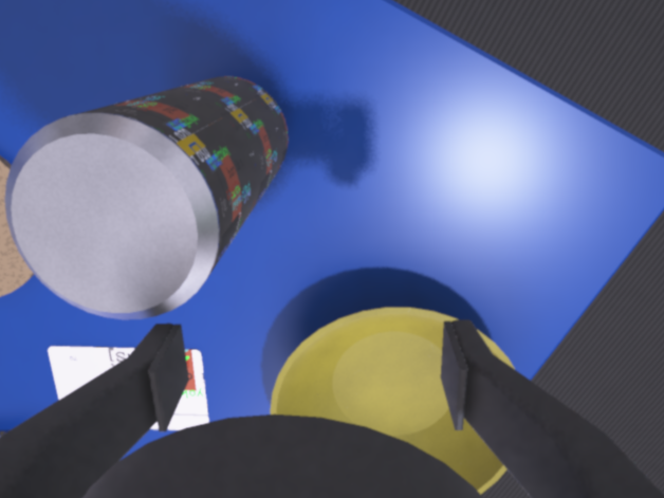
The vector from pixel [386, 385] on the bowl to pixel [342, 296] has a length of 56mm.
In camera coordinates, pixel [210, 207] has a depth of 130mm.
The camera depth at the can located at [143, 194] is 127mm.
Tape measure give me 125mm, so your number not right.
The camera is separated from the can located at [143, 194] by 125mm.
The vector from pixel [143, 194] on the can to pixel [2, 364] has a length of 241mm.
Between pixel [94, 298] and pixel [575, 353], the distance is 1362mm.
